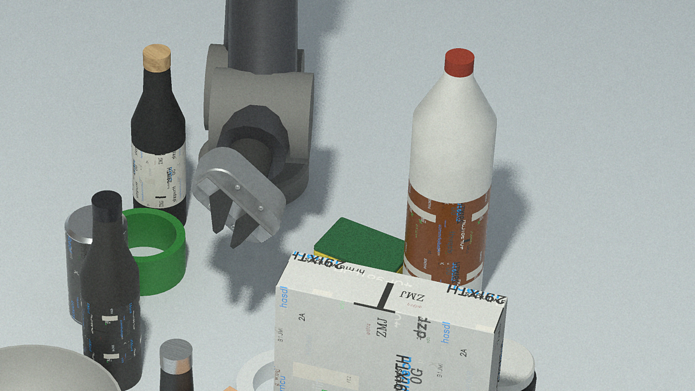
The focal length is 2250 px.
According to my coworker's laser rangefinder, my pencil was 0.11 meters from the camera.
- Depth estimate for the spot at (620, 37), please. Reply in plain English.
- Relative to the camera, the spot at (620, 37) sits at a depth of 2.9 meters.
